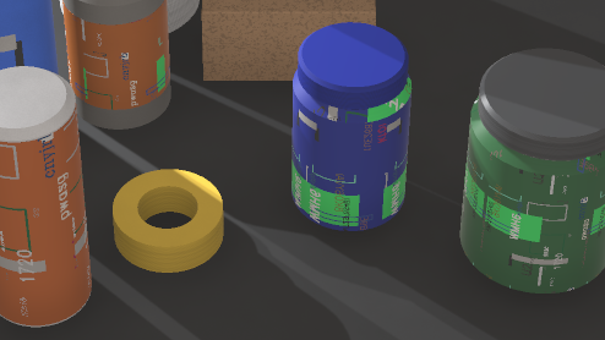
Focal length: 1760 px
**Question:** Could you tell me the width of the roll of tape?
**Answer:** ~0.057m

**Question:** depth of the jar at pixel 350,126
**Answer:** ~0.884m

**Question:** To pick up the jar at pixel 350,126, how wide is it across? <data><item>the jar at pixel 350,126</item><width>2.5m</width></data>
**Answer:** That 2.5m doesn't fit this picture. I'd estimate 0.059m.

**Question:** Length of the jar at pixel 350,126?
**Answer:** ~0.111m

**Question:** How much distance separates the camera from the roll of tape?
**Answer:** ~0.909m

